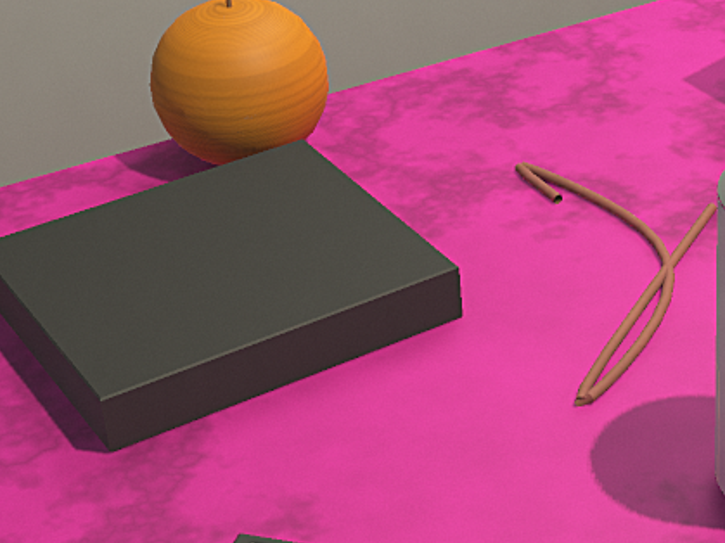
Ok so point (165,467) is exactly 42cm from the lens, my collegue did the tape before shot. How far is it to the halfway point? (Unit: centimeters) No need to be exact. It works out to 21cm.
